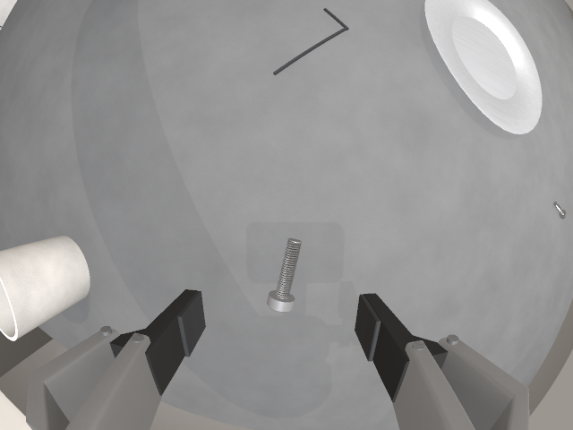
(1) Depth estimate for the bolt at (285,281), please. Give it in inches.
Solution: 6.4
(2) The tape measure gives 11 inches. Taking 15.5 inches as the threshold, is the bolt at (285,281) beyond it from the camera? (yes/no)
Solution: No
